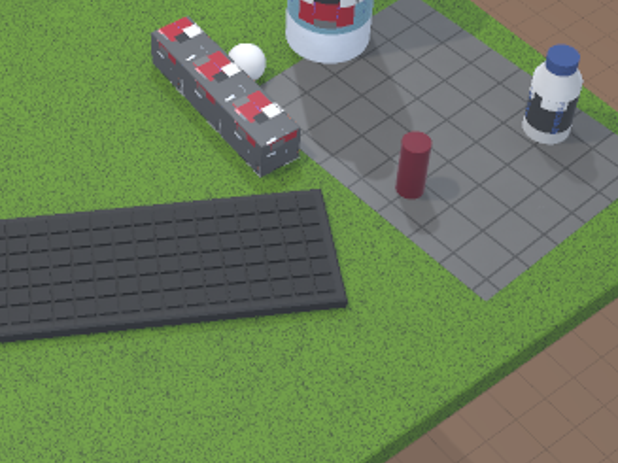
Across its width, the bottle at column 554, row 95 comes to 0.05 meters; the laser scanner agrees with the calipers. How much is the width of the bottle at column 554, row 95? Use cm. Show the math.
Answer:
True span = 5.0 cm (your figure)
Answer: 5.0 cm
